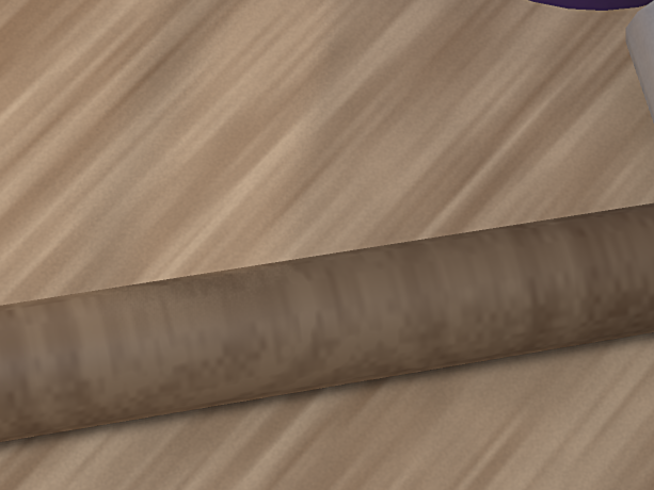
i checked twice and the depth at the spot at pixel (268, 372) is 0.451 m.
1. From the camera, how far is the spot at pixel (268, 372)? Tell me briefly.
The depth is 0.451 m.
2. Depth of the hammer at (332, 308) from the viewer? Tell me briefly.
0.452 m from the camera.
